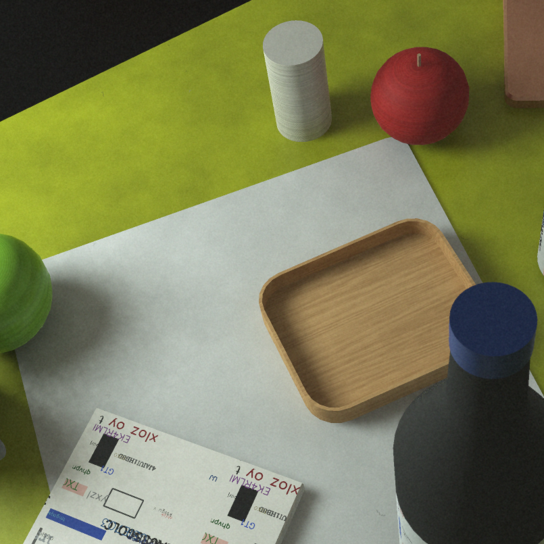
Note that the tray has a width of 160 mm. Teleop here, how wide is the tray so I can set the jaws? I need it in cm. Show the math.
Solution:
Real span = 16.0 cm (as stated)
No estimate is needed, so the answer is 16.0 cm.
